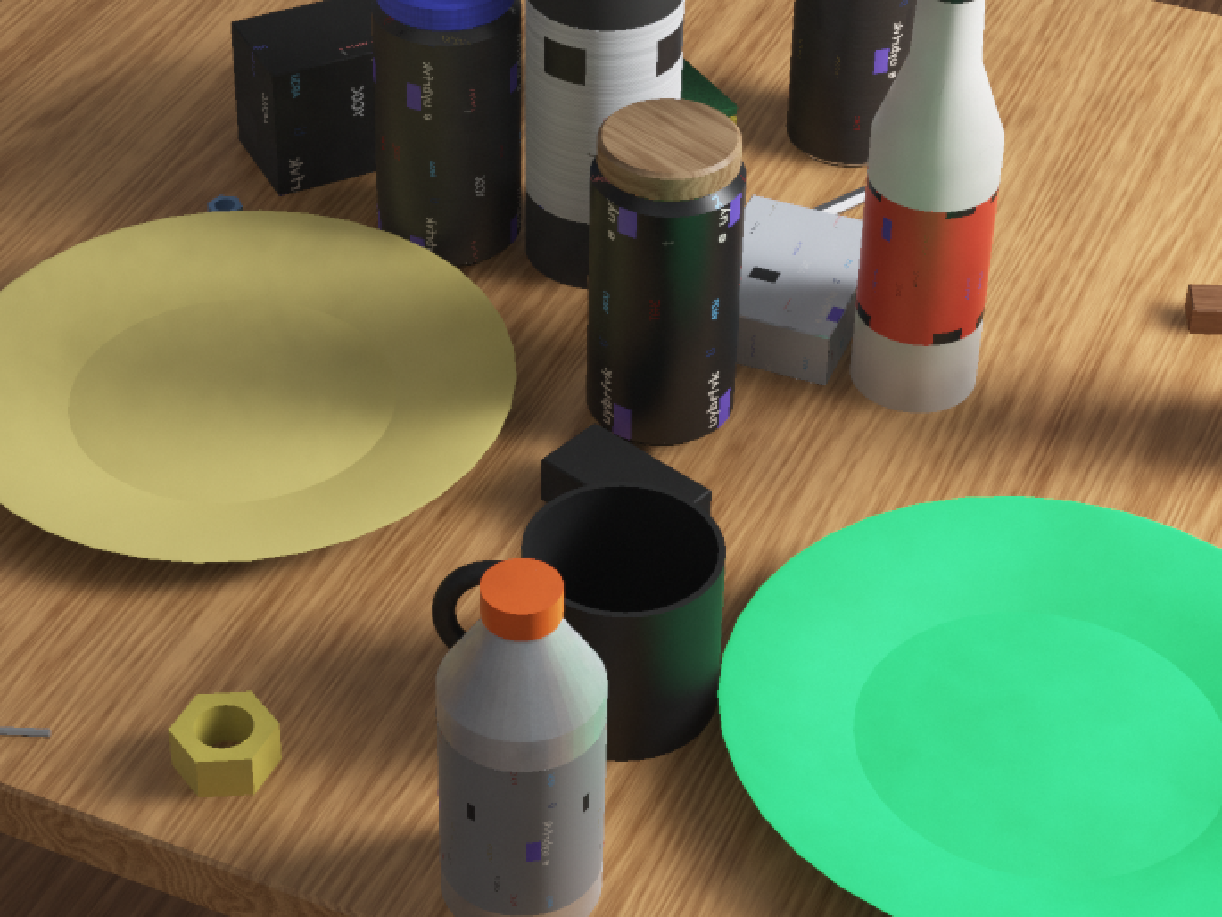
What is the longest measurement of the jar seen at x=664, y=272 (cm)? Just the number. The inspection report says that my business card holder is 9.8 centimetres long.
16.1
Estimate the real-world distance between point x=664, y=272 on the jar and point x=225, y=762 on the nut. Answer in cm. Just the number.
29.4
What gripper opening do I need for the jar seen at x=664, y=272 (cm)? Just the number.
6.8
